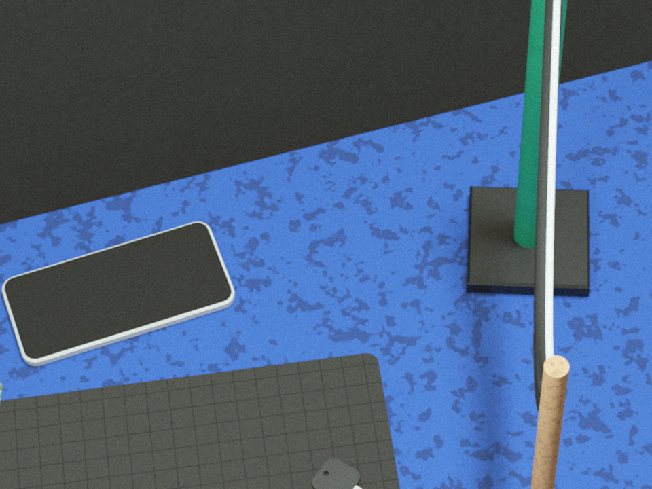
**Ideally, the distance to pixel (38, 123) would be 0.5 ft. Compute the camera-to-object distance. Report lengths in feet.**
6.3

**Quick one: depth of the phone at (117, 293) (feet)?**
5.2

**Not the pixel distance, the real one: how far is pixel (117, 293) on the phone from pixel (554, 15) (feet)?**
1.5

